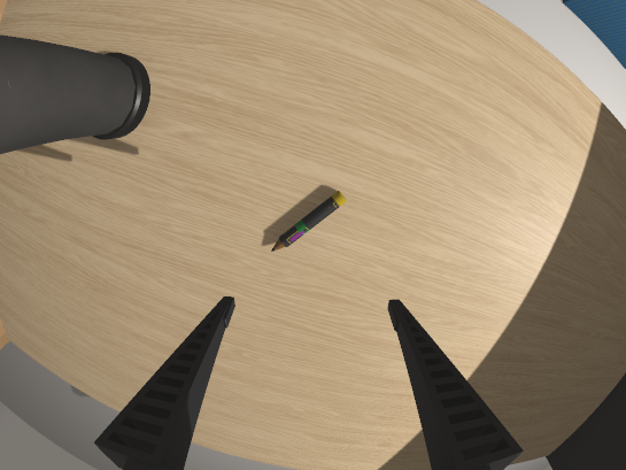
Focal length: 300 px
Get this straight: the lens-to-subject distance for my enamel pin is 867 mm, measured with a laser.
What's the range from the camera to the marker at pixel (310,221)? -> 270 mm
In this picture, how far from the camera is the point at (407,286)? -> 309 mm
